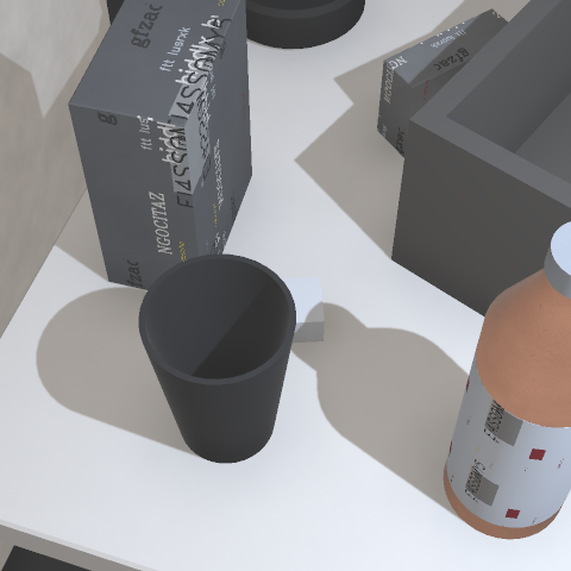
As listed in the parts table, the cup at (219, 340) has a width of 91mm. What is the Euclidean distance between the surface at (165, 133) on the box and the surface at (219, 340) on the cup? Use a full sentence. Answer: The distance from the surface at (165, 133) on the box to the surface at (219, 340) on the cup is 153mm.
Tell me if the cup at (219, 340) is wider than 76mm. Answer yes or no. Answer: Yes.
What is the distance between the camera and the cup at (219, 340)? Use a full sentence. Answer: The distance from the camera to the cup at (219, 340) is 745mm.
